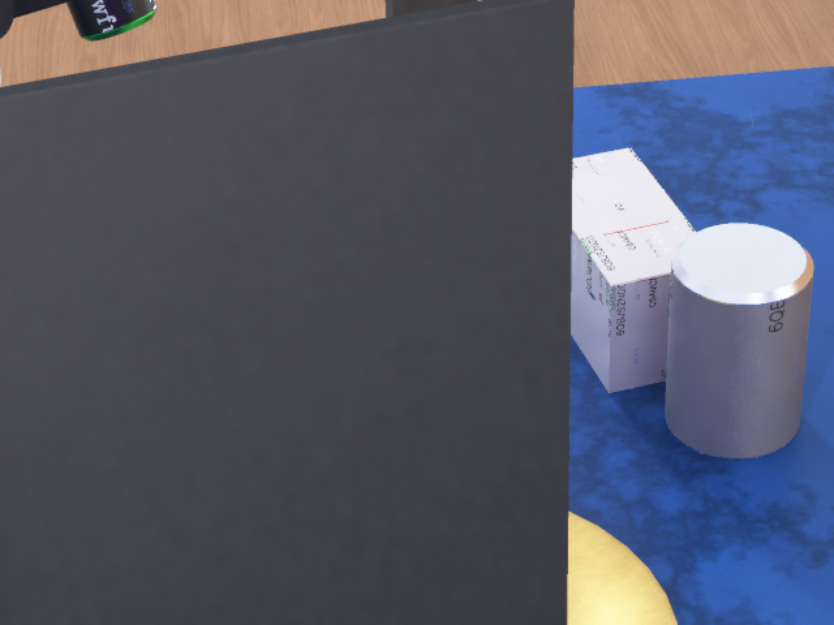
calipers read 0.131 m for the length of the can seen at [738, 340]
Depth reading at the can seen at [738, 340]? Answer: About 1.141 m.
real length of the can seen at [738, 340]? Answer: 0.131 m.
